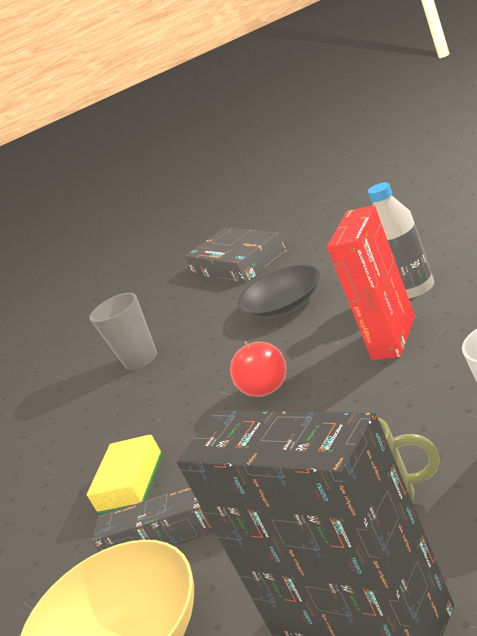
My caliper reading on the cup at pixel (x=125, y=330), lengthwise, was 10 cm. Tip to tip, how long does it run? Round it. 10 cm
